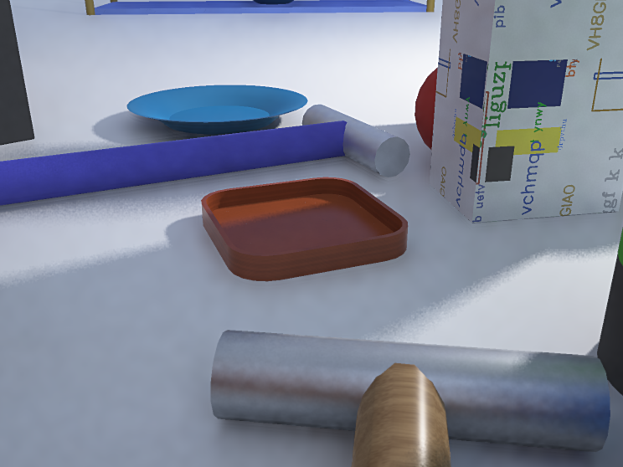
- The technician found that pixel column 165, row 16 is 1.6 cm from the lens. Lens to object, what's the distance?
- Roughly 1.558 metres. The 1.6 cm figure must have the wrong number or unit.
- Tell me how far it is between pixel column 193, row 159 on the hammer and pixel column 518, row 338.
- 0.235 metres
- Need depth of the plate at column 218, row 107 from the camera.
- 0.588 metres
